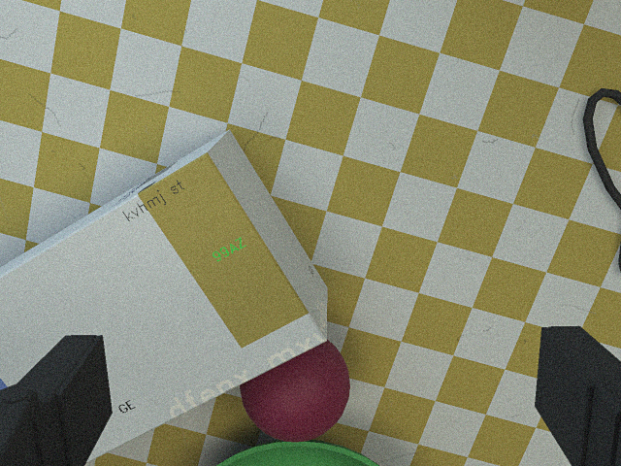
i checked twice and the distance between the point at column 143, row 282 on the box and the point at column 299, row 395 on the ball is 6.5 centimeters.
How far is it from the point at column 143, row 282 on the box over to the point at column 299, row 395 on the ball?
6.5 centimeters
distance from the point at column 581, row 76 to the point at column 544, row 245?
I get 6.1 centimeters.
